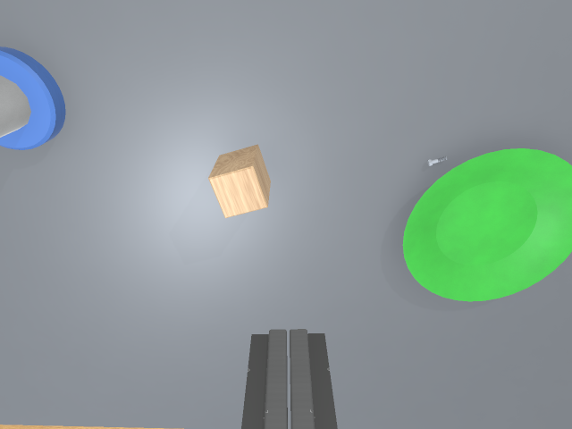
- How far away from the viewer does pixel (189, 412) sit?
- roughly 580 mm
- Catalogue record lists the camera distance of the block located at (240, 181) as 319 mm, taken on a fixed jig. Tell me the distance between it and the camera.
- 319 mm
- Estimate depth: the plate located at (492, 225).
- roughly 405 mm
